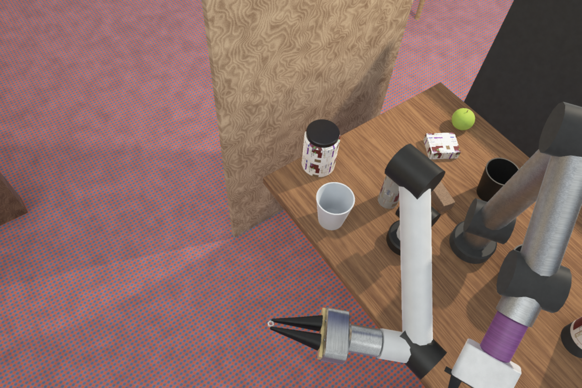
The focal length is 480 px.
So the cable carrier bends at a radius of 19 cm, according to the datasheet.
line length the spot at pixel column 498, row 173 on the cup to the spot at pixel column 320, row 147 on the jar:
48 cm.
